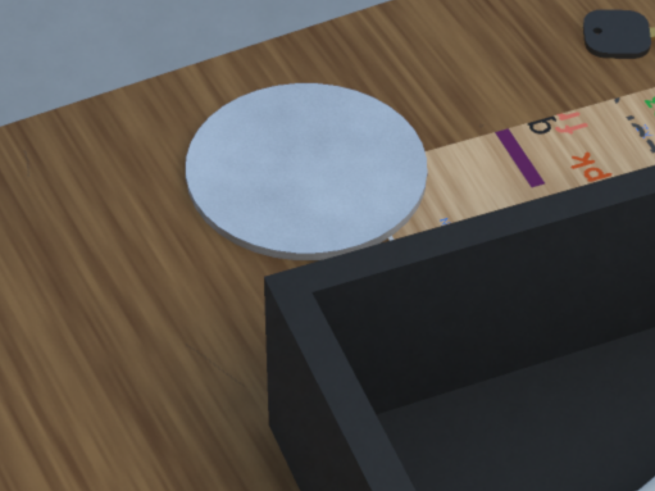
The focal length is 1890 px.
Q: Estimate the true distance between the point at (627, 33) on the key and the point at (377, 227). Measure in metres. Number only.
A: 0.154
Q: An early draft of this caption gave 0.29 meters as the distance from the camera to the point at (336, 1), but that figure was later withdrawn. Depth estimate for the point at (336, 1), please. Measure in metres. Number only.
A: 1.996
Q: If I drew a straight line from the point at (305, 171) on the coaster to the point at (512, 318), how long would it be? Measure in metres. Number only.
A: 0.124
